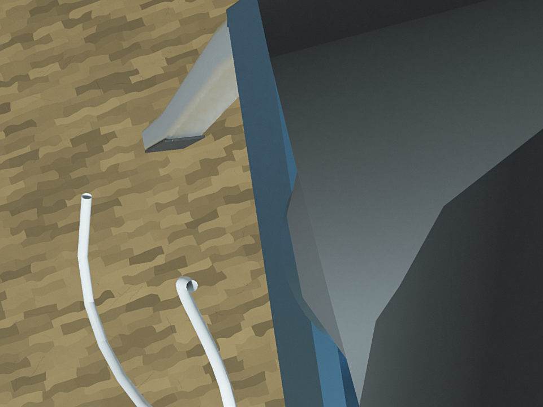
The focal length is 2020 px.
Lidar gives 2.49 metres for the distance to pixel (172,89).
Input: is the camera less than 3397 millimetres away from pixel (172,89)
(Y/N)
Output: Y
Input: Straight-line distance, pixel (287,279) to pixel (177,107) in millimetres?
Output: about 162 millimetres
